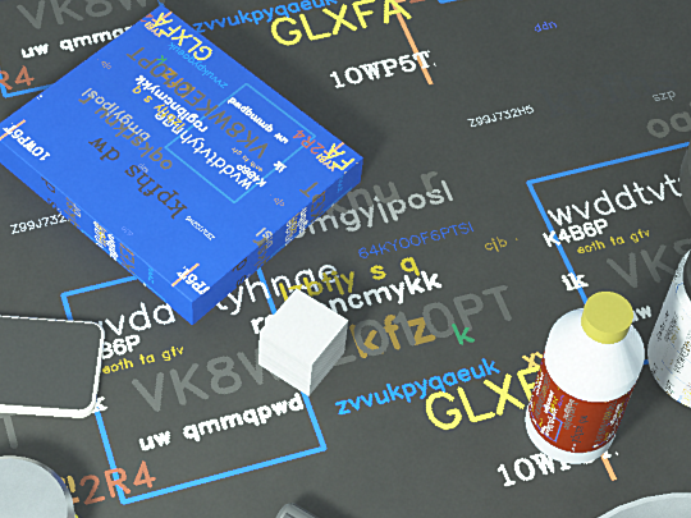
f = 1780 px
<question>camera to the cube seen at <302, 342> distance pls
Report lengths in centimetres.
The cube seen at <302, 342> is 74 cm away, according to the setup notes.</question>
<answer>74</answer>
